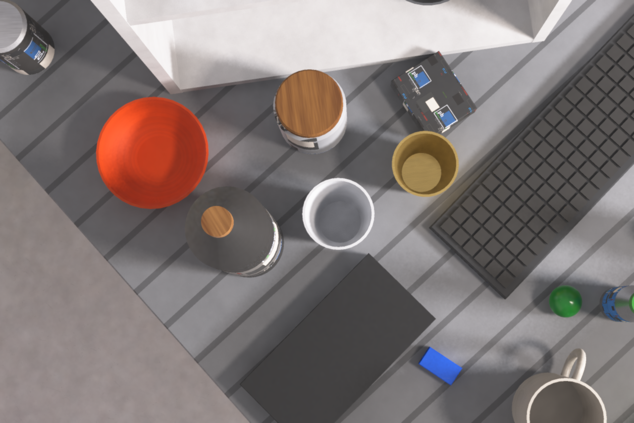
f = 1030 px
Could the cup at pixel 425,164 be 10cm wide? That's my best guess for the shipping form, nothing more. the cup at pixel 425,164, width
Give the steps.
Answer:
Depth ~ 124.8 cm
Endpoints: (395, 149), (454, 178)
Span in pixels = sqrt((454 - 395)**2 + (178 - 149)**2) = 66 px
Actual span = depth * span in pixels / focal length = 124.8 * 66 / 1030 = 8.0 cm
